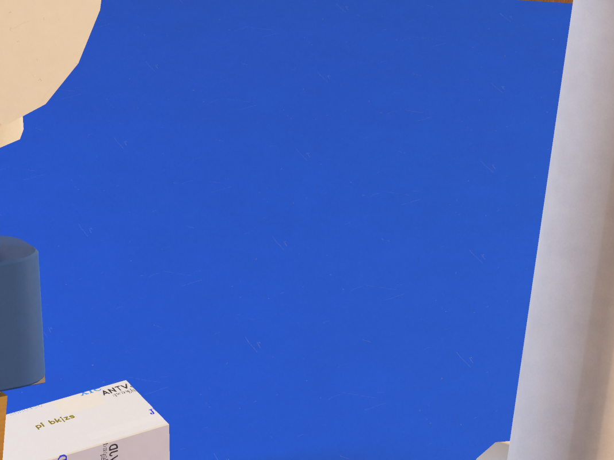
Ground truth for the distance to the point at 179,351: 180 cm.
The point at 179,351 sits 180 cm from the camera.
